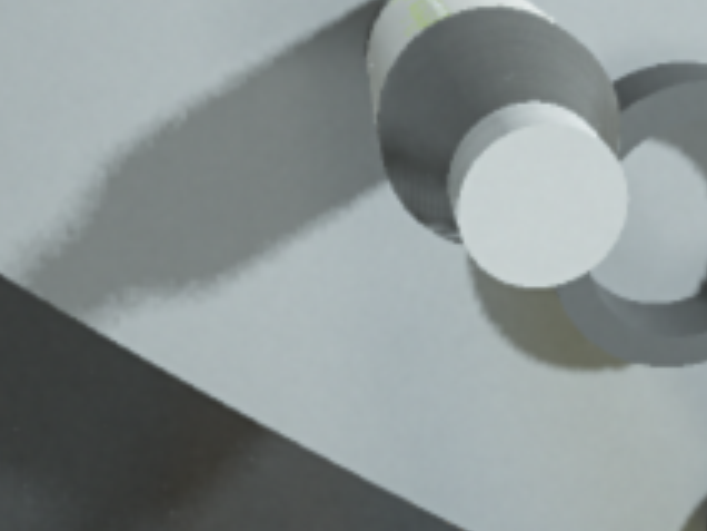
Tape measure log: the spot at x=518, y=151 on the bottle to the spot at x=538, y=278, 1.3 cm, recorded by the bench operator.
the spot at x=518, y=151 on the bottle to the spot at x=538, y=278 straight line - 1.3 cm
